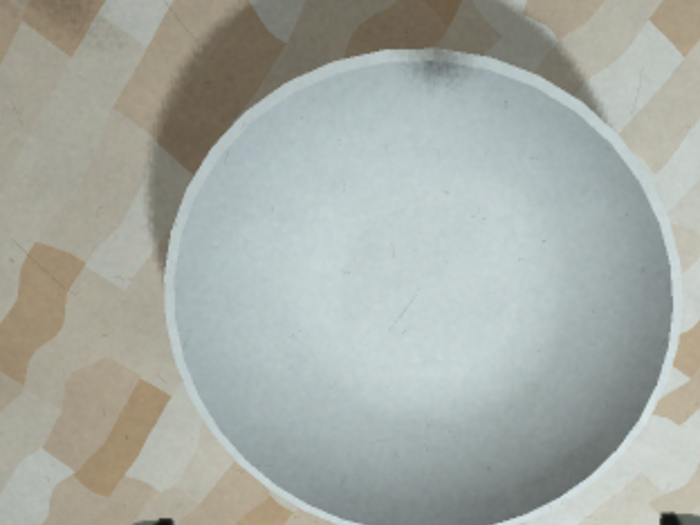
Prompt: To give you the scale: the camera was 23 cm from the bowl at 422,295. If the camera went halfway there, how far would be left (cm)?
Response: 11.5 cm

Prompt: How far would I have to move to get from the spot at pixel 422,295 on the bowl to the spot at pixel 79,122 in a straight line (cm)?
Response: 13.4 cm

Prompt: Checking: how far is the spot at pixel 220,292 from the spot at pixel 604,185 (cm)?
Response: 13.1 cm

